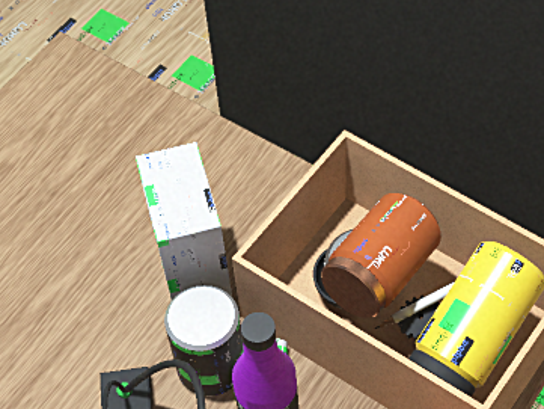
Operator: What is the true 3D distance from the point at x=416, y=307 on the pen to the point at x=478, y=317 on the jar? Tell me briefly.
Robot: Approximately 106 mm.
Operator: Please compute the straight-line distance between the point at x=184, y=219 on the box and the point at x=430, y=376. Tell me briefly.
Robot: 284 mm or so.
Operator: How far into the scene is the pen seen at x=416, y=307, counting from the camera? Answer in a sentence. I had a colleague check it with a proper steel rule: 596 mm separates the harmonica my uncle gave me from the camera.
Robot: Its depth is about 1247 mm.
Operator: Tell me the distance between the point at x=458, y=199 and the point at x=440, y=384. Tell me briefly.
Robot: Roughly 216 mm in a straight line.
